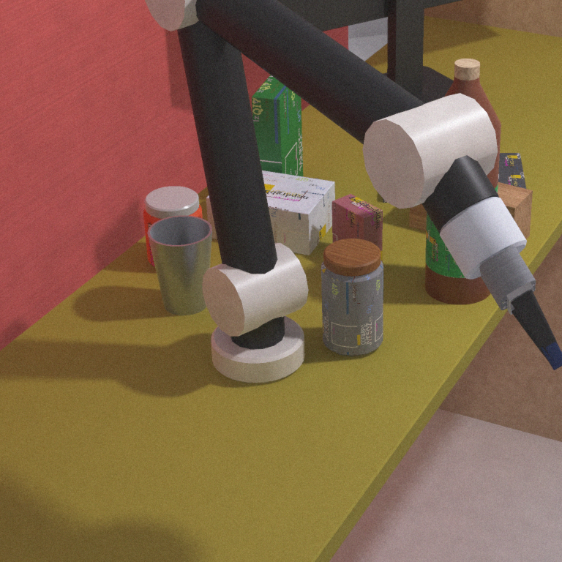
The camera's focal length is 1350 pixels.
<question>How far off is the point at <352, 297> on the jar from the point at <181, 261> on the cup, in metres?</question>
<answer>approx. 0.23 meters</answer>
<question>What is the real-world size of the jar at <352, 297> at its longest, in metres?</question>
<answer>approx. 0.14 meters</answer>
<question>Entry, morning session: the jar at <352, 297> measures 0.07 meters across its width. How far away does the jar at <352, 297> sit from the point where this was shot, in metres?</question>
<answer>approx. 1.54 meters</answer>
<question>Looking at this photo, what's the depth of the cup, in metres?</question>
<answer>approx. 1.61 meters</answer>
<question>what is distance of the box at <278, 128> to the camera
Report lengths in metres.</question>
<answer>approx. 1.83 meters</answer>
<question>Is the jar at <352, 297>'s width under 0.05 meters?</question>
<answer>no</answer>
